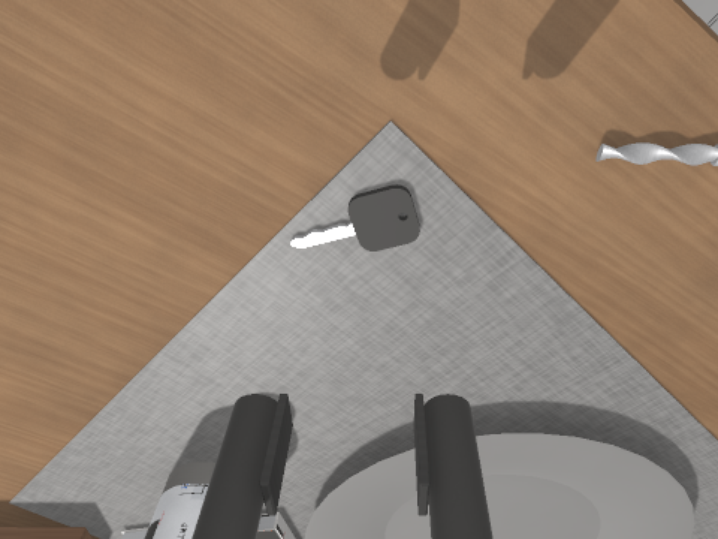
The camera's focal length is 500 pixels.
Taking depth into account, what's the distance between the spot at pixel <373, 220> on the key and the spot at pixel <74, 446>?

0.247 metres.

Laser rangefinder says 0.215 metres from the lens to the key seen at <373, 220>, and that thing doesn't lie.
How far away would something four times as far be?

0.86 metres.

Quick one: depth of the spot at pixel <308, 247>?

0.229 metres.

